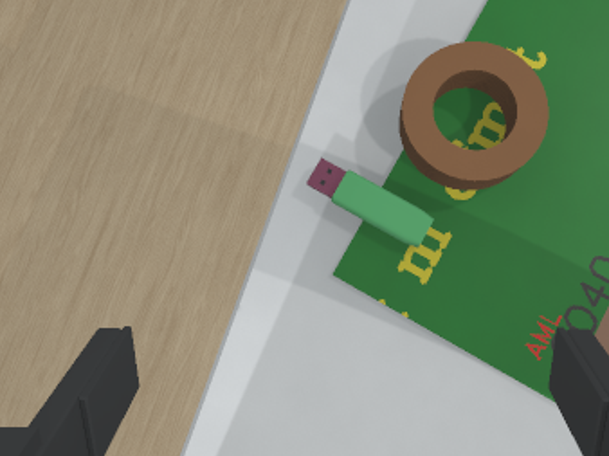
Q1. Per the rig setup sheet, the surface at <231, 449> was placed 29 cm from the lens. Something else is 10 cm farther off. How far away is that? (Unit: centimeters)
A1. 39

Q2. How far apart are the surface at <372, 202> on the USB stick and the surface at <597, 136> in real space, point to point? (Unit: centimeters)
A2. 12

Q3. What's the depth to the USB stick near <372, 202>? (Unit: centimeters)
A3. 28.7

